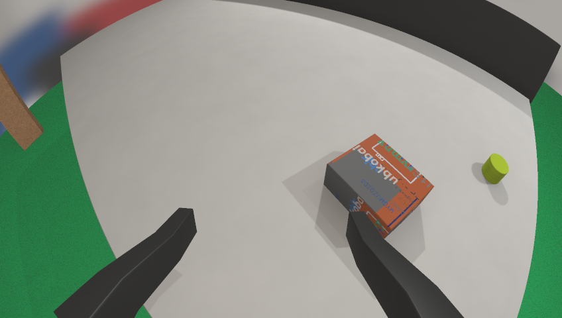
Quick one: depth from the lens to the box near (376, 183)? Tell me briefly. That's 24.4 cm.
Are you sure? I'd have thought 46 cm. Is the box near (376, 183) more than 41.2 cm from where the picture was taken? Nope.
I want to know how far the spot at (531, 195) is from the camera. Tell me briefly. Close to 25.1 cm.
